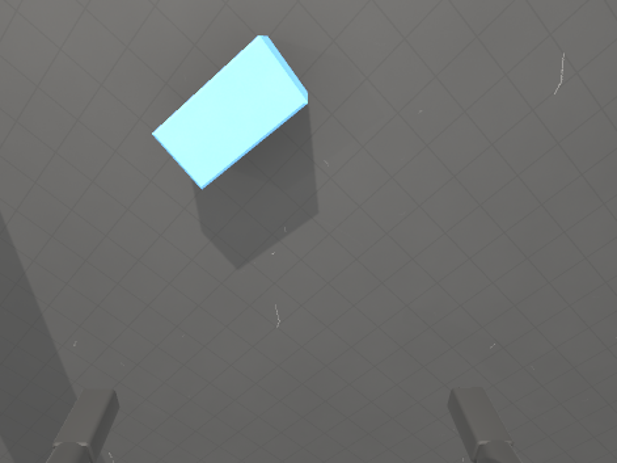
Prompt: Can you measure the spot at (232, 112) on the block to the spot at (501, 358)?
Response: The direct distance between the spot at (232, 112) on the block and the spot at (501, 358) works out to 0.237 m.

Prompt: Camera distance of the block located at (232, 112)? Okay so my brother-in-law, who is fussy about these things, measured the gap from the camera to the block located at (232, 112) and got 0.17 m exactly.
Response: The depth at the block located at (232, 112) is 0.17 m.

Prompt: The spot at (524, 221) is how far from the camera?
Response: The z-distance from the camera to the spot at (524, 221) is 0.239 m.

